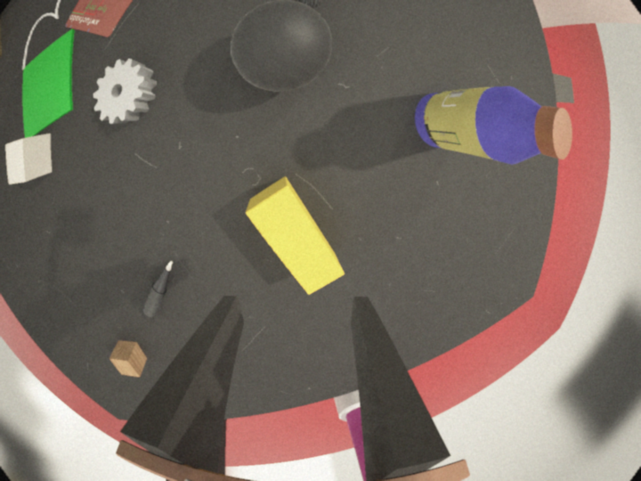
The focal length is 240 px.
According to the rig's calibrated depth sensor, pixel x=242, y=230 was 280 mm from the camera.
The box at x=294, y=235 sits 239 mm from the camera.
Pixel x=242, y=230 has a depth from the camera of 280 mm.
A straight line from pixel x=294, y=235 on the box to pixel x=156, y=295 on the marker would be 212 mm long.
